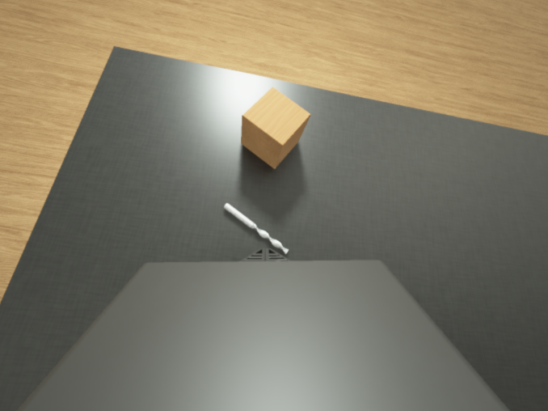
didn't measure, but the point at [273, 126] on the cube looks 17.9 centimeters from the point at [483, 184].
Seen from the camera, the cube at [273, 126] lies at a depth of 18.9 centimeters.
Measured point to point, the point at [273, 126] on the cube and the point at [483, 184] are 25 centimeters apart.
